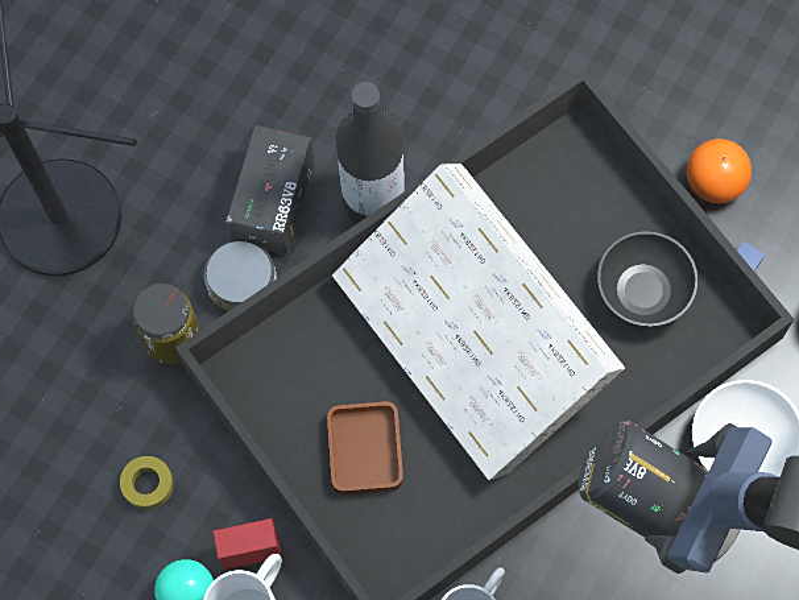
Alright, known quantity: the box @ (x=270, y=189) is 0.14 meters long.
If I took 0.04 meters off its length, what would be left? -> 0.1 meters
